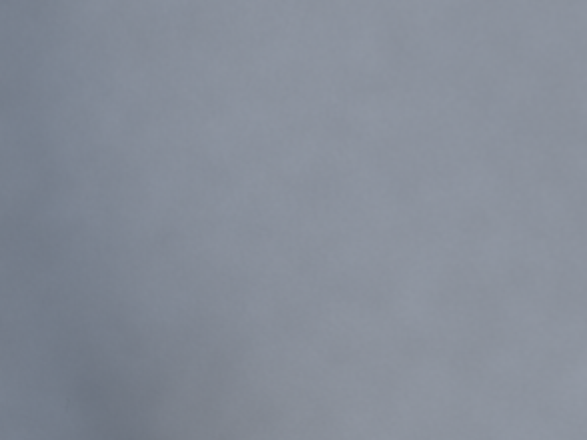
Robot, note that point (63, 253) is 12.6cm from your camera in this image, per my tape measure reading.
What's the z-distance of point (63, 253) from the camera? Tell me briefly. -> Depth: 12.6cm.
